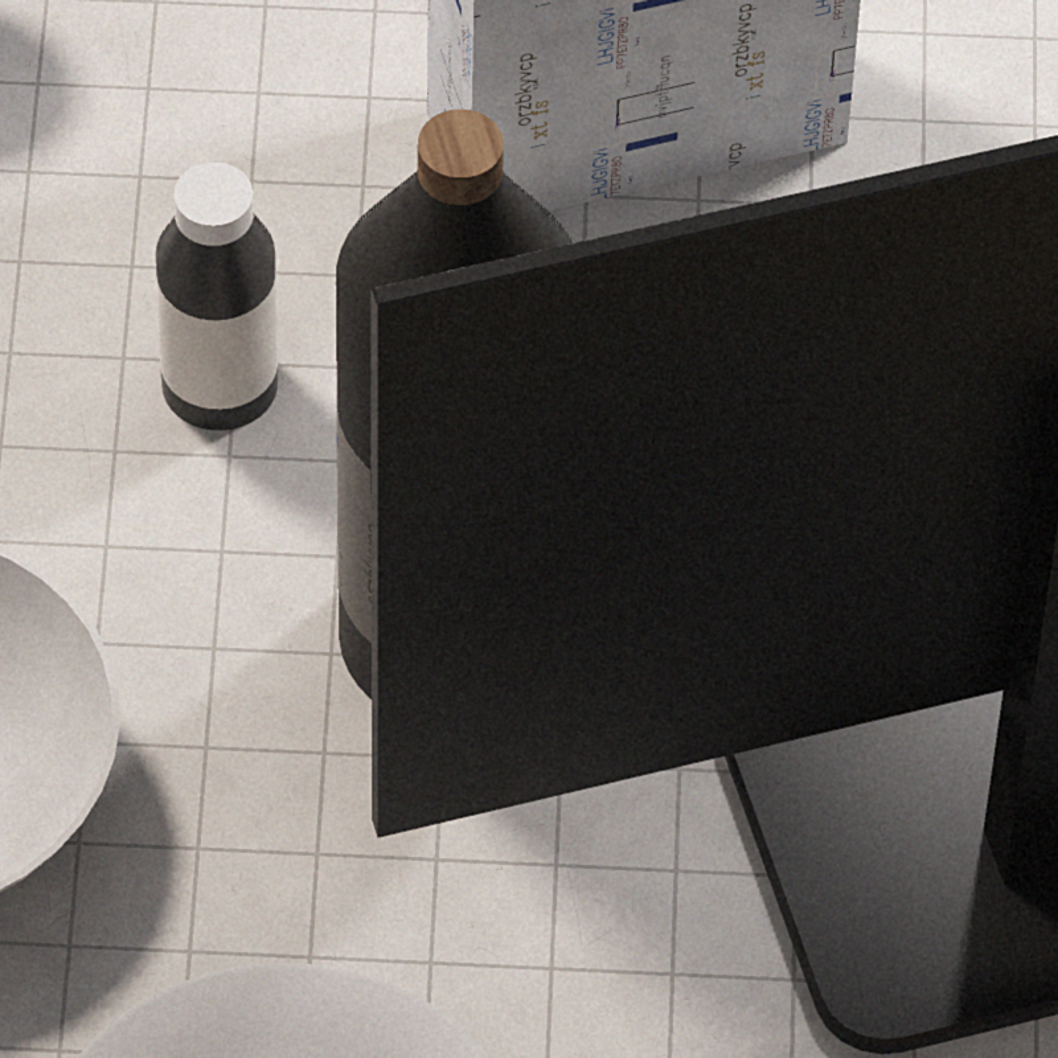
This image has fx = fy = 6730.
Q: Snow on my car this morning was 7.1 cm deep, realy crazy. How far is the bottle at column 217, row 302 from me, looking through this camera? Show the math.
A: True span ~ 4.5 cm
Endpoints: (158, 299), (275, 294)
Span in pixels = sqrt((275 - 158)**2 + (299 - 294)**2) = 117 px
Depth = focal length * true span / span in pixels = 6730 * 4.5 / 117 = 258.8 cm
